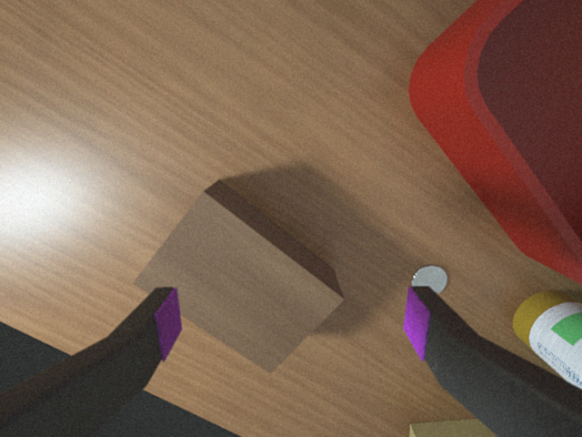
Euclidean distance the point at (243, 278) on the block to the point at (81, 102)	5.1 inches
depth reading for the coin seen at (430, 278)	7.7 inches
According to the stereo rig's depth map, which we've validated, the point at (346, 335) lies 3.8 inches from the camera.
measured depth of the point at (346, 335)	3.8 inches
